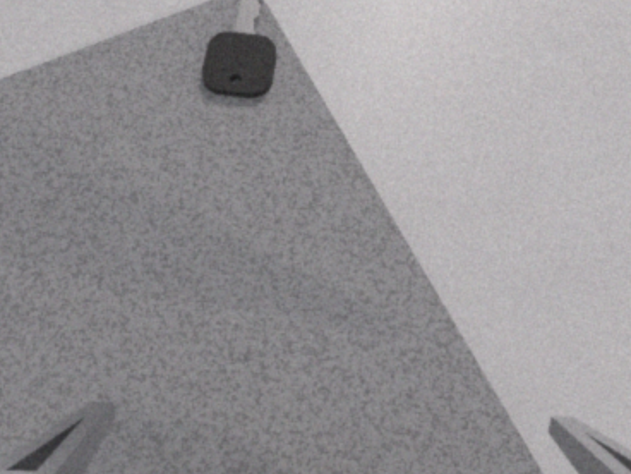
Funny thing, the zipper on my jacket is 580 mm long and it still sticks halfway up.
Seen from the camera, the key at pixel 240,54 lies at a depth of 164 mm.
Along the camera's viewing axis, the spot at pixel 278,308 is 136 mm out.
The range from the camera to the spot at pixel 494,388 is 134 mm.
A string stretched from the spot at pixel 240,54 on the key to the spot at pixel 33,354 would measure 117 mm.
